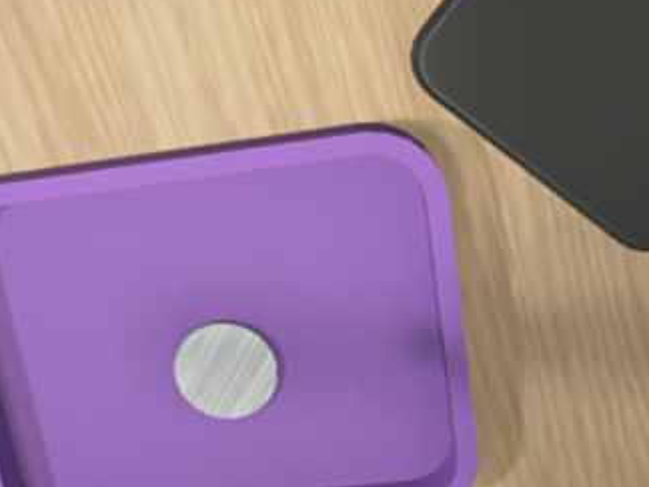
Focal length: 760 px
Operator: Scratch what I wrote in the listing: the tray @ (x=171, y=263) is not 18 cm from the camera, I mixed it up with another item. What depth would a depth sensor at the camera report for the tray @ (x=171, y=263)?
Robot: 17.5 cm
